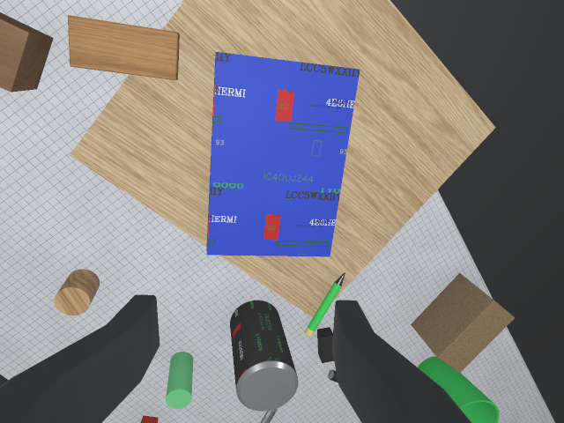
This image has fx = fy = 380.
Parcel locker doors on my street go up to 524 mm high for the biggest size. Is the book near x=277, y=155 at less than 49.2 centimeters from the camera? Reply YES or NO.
YES
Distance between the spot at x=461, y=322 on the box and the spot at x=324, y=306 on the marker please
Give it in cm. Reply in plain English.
Around 17.8 centimeters.
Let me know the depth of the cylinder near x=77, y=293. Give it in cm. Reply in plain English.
Roughly 41.1 centimeters from the viewpoint.
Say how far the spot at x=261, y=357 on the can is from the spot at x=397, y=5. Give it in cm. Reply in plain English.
It comes to 128.8 centimeters.
